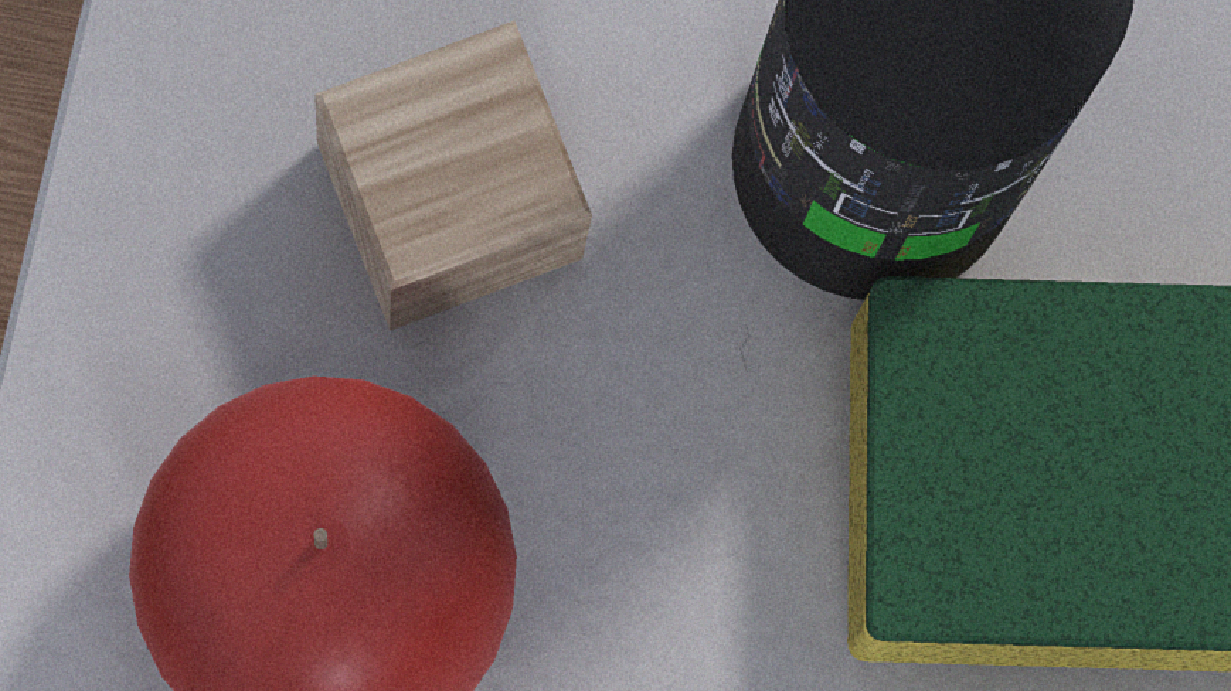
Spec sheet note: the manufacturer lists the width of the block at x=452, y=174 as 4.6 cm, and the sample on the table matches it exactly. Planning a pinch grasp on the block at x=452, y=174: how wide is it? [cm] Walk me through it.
True size: about 4.6 cm (as stated)
So the width is 4.6 cm.
